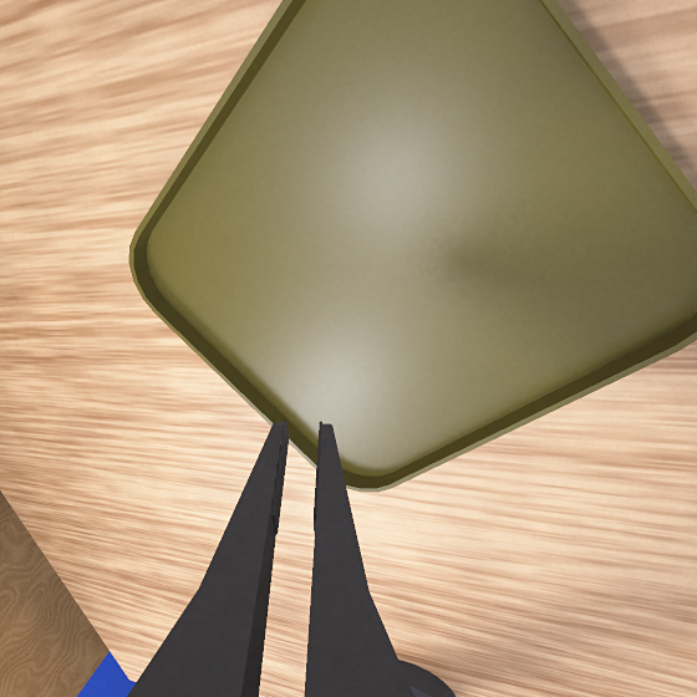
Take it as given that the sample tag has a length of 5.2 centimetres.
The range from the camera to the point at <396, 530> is 32.4 centimetres.
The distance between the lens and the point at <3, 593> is 56.1 centimetres.
